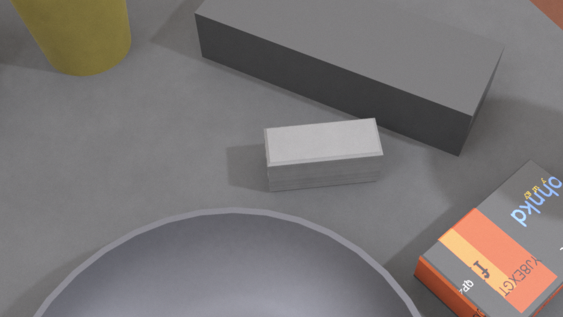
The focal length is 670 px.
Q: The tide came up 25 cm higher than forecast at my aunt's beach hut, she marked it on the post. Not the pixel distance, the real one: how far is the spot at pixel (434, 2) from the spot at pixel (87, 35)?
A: 21.1 cm
